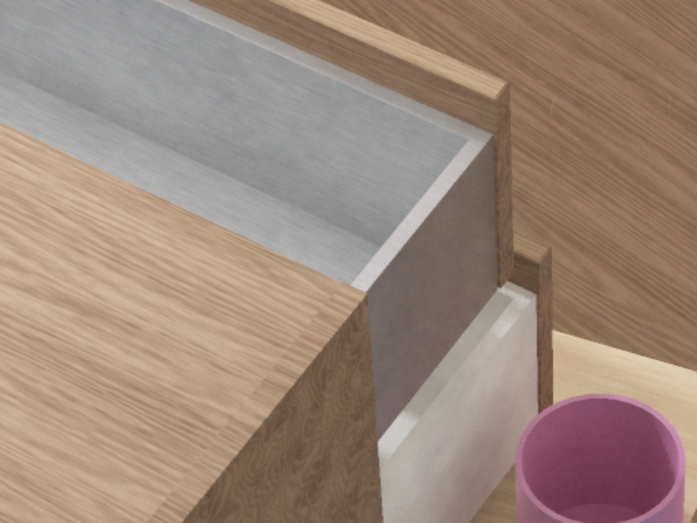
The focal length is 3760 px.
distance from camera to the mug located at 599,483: 1.92 meters.
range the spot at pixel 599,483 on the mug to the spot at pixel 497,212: 0.21 meters.
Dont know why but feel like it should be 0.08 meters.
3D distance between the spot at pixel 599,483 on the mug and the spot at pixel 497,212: 0.21 meters.
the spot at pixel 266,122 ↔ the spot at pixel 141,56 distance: 0.07 meters.
